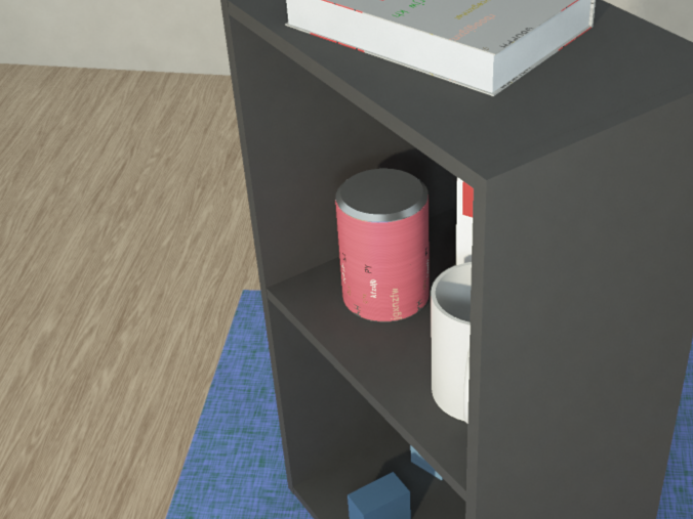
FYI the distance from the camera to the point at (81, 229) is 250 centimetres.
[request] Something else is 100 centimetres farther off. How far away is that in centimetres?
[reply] 350 centimetres
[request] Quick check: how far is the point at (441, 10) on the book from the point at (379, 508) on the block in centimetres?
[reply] 45.3 centimetres
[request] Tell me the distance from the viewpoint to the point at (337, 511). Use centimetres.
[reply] 92.8 centimetres
